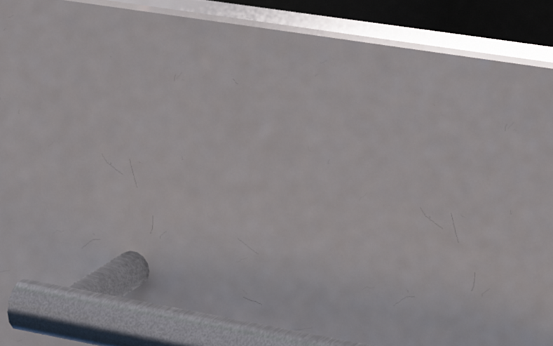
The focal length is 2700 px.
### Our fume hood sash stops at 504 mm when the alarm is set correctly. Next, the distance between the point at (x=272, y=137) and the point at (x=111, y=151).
40 mm

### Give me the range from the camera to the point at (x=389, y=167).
554 mm

